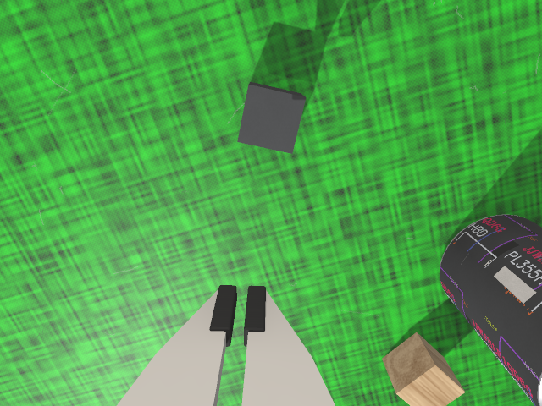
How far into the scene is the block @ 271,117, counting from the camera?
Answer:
Approx. 20.3 cm
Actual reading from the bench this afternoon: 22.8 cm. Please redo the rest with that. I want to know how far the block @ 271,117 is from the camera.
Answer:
22.8 cm
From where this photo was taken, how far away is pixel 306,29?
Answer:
Approx. 24.3 cm
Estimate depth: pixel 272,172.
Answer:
Approx. 27.4 cm
